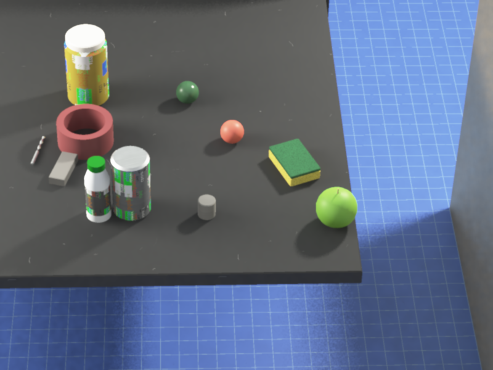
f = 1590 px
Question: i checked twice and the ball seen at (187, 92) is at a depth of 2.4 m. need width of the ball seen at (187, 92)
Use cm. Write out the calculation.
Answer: Depth ≈ 240.0 cm (given)
Opposite edges: (176, 92), (198, 92)
Apparent size = 198 − 176 = 22 px
Actual size = depth × apparent size / focal length = 240.0 × 22 / 1590 = 3.3 cm
